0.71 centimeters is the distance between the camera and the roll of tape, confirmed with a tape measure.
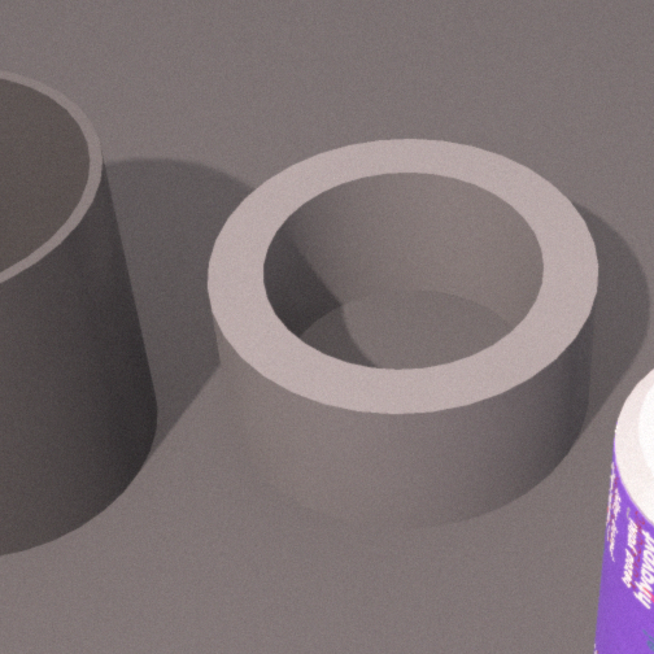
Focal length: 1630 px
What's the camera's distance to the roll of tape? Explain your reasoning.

0.71 centimeters can't be right, so I'll go by the picture.
True span ≈ 10.1 cm
Edges: (212, 319), (592, 347)
Apparent span = sqrt((592 - 212)^2 + (347 - 319)^2) = 381 px
Depth = focal length * true span / apparent span = 1630 * 10.1 / 381 = 43.2 cm
